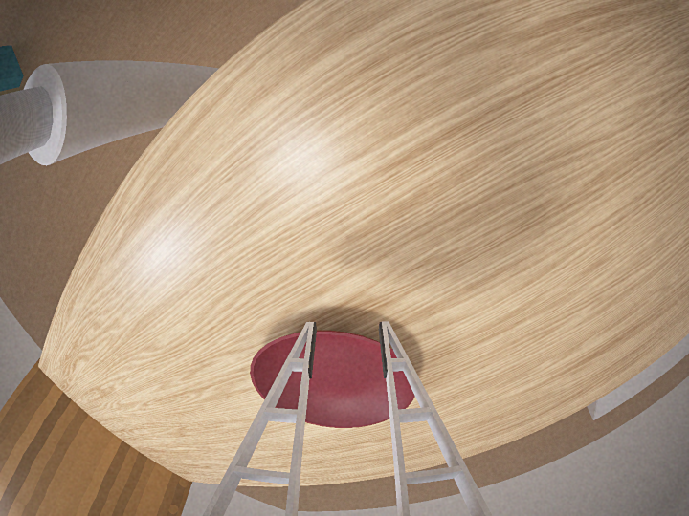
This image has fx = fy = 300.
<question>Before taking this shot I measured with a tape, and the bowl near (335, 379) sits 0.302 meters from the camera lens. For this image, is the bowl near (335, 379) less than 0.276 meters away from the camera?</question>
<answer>No</answer>
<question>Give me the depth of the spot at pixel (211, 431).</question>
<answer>0.431 meters</answer>
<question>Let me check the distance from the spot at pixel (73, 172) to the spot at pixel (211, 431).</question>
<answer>1.932 meters</answer>
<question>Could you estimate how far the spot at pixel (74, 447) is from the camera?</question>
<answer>0.47 meters</answer>
